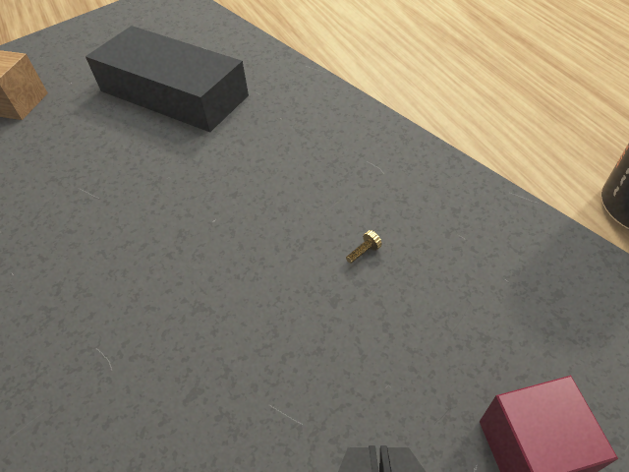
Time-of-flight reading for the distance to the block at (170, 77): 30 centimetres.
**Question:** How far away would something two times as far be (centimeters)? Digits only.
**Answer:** 60

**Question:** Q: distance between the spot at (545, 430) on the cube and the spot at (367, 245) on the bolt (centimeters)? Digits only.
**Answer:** 11.1

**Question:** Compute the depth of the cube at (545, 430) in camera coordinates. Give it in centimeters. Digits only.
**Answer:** 16.1

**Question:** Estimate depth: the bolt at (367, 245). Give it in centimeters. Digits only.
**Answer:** 24

